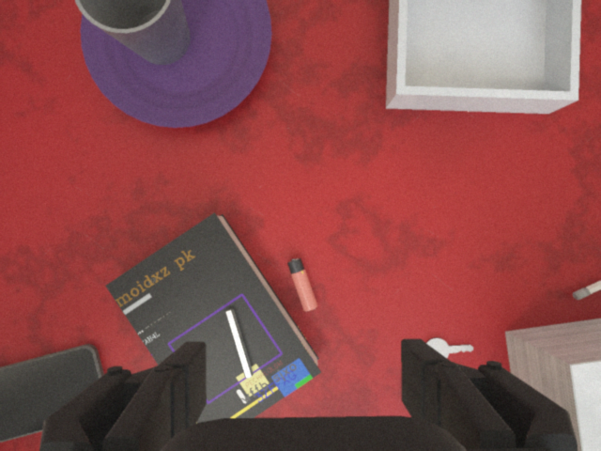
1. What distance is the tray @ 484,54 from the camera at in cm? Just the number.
36.7
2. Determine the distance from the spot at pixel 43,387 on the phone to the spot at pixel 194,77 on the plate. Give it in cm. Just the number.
33.5
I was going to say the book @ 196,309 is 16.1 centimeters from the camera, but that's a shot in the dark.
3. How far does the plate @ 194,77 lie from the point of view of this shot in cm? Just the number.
36.5
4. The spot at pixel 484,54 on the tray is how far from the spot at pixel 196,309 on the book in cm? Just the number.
37
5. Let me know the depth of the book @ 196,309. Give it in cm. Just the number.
33.2
